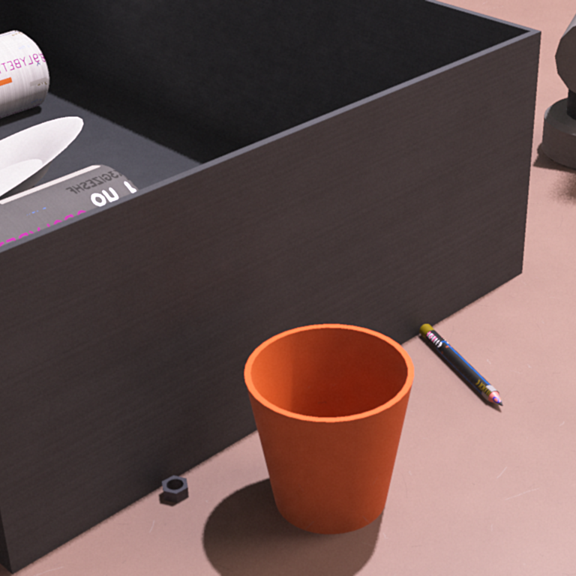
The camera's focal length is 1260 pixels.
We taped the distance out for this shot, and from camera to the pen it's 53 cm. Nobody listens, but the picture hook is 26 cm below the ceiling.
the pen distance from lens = 53 cm
